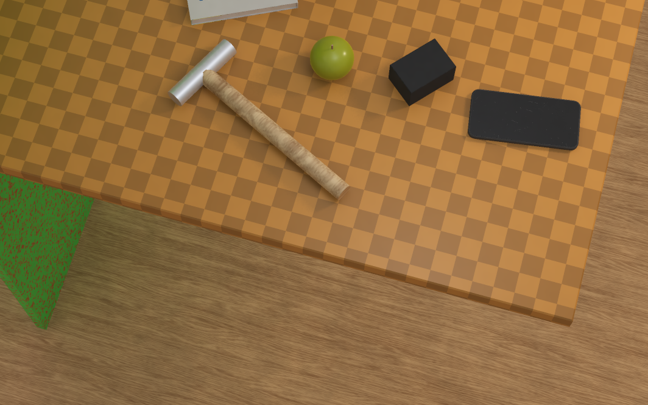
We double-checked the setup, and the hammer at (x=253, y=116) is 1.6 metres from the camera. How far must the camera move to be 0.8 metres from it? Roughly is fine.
Going by the figure you gave, it's 0.8 metres.

